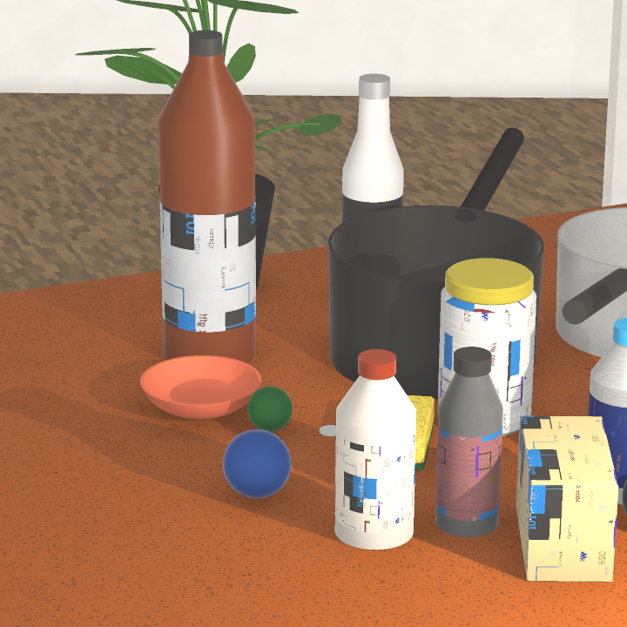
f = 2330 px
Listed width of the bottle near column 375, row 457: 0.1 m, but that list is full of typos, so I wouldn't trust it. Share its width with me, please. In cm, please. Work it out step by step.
Distance ≈ 183.5 cm
Edges: (335, 449), (414, 449)
Size in the image = 414 - 335 = 79 px
Real size = distance × size in the image / focal length = 183.5 × 79 / 2330 = 6.2 cm
